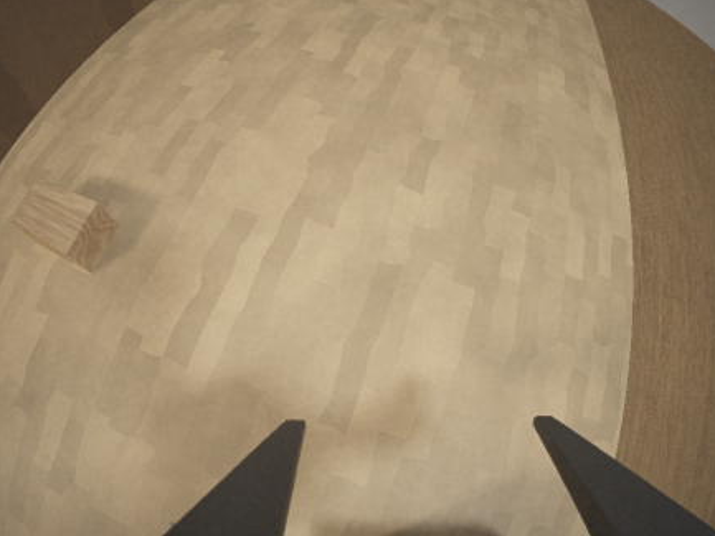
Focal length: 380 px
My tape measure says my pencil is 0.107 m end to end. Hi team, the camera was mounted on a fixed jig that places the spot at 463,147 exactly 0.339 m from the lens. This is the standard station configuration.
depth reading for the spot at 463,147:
0.339 m
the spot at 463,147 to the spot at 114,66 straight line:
0.425 m
